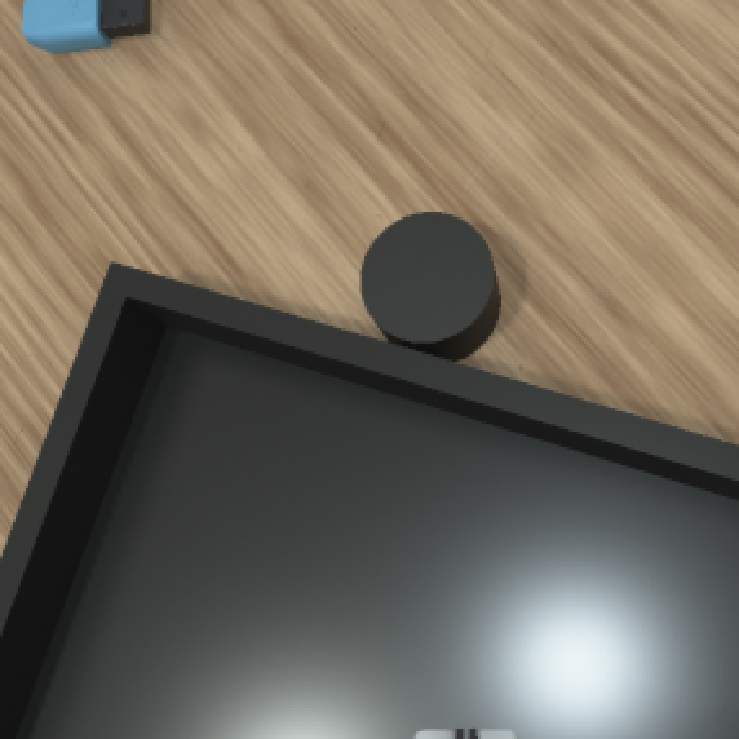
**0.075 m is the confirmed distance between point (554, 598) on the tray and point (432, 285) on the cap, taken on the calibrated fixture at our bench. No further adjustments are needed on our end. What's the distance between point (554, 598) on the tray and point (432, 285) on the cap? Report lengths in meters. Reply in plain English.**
I get 0.075 m.

